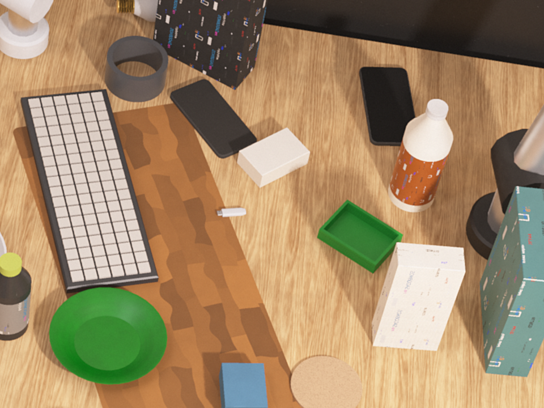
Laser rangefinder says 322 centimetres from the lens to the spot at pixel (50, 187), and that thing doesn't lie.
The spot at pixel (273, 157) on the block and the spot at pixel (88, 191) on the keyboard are 33 centimetres apart.
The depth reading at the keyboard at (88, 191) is 322 centimetres.
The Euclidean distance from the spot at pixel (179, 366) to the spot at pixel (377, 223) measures 45 centimetres.
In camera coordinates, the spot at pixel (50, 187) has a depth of 322 centimetres.
